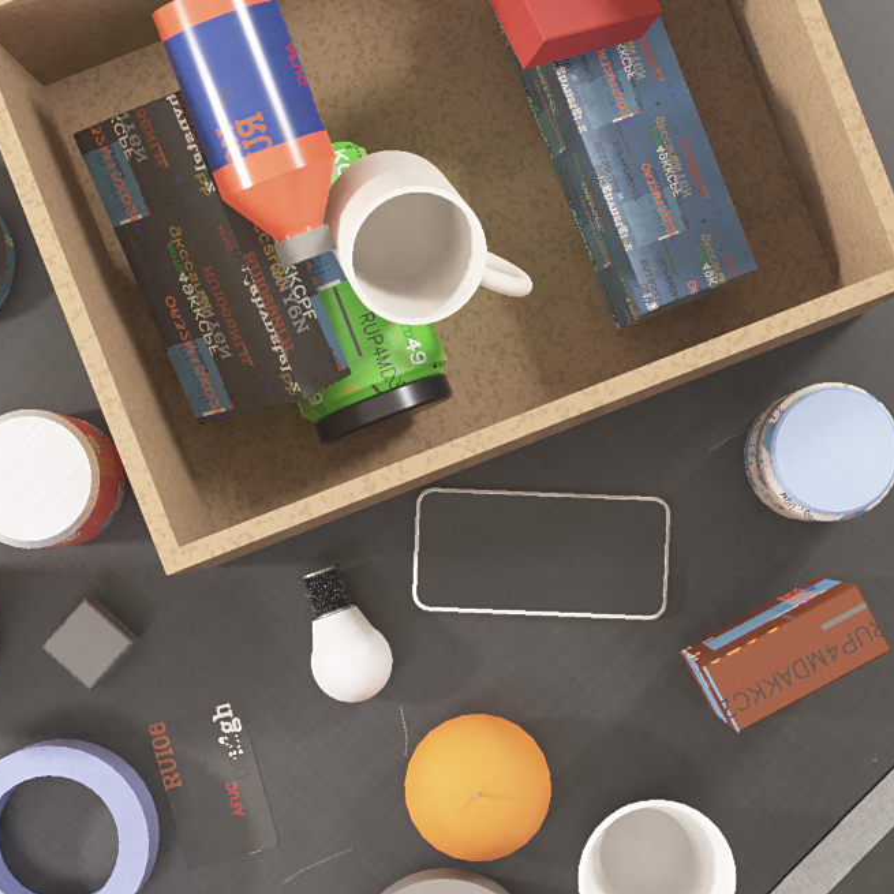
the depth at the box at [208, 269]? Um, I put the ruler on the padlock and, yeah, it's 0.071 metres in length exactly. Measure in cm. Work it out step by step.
Real size ~ 17.3 cm
Endpoints: (147, 103), (279, 406)
Size in pixels = sqrt((279 - 147)**2 + (406 - 103)**2) = 331 px
Focal length ~ 2740 px
Distance = focal length * real size / size in pixels = 2740 * 17.3 / 331 = 143.2 cm
